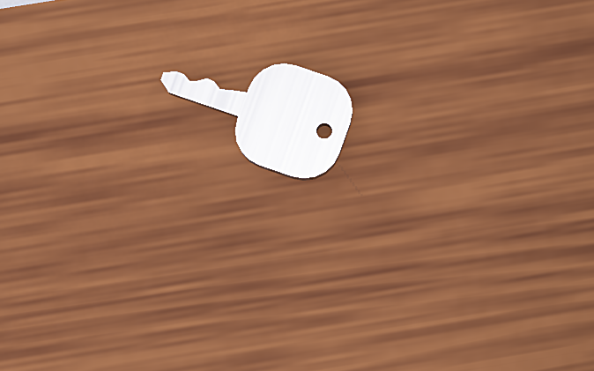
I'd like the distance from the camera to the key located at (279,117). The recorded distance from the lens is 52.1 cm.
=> 52.1 cm
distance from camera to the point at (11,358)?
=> 51.8 cm
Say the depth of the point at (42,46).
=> 53 cm
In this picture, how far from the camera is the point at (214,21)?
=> 53 cm
